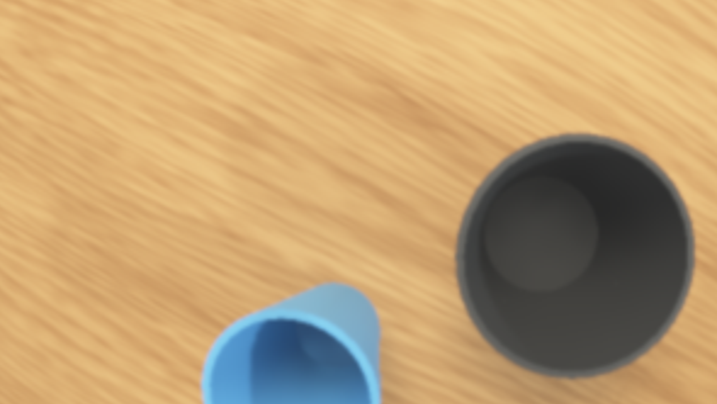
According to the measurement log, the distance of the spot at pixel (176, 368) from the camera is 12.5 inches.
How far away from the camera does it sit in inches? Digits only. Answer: 12.5
